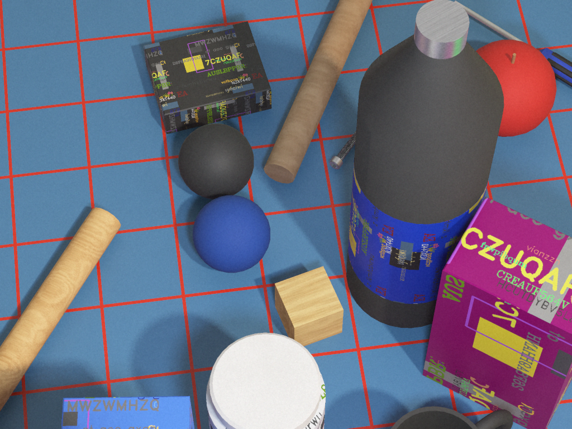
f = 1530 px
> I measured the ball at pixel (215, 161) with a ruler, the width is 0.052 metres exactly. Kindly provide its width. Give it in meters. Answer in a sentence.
It's 0.052 metres.
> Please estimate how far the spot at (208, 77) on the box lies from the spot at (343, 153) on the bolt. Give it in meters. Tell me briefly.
Straight line: 0.112 metres.
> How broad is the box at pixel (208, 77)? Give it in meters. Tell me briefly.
0.081 metres
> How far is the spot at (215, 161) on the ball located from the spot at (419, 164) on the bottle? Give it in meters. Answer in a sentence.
I get 0.227 metres.
